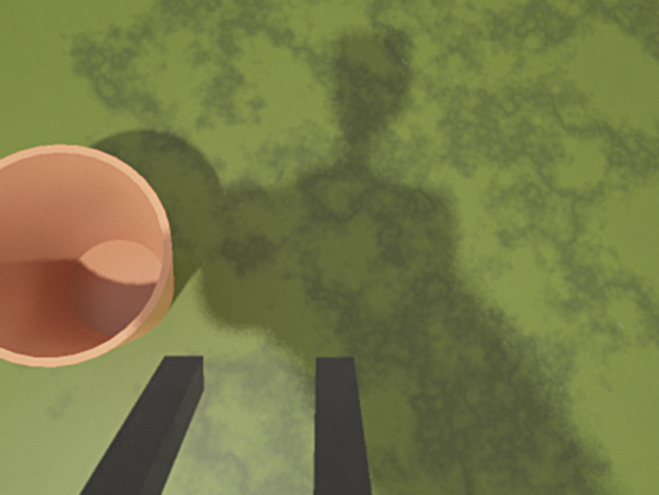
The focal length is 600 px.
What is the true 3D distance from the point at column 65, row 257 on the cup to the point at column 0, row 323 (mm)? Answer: 79 mm
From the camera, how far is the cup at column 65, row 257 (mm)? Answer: 306 mm
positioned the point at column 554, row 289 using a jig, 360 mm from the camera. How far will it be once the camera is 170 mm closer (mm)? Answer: 190 mm
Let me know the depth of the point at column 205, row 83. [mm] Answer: 356 mm
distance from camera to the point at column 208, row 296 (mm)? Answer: 333 mm
